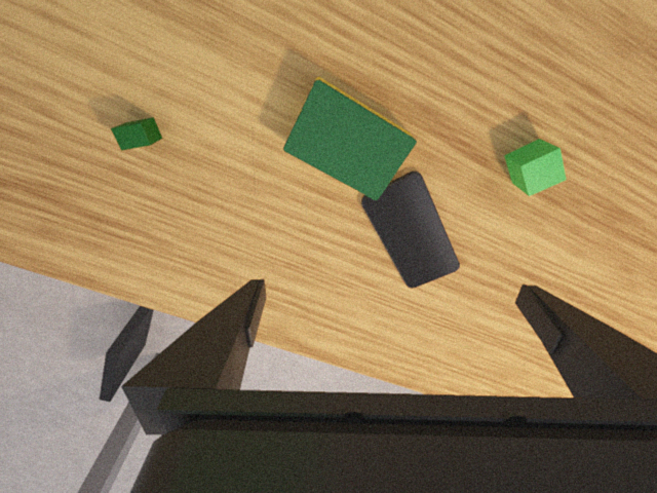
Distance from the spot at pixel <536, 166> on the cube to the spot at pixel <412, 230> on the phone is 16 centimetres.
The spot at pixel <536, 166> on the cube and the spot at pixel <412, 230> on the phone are 16 centimetres apart.
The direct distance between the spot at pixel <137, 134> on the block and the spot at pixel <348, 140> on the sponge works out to 23.4 centimetres.
